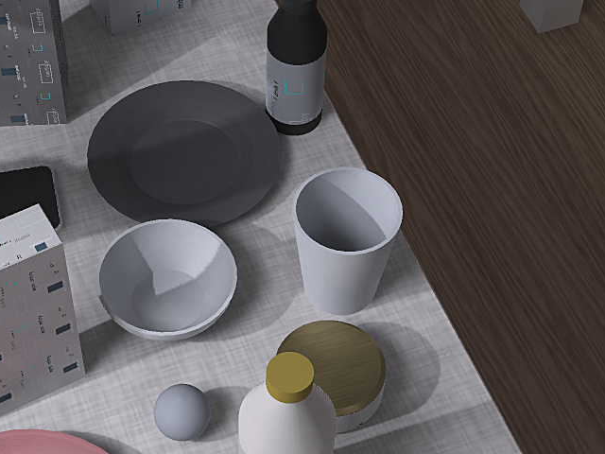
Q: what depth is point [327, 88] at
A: about 2.475 metres
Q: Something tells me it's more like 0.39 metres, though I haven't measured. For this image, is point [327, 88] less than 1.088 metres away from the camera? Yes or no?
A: no
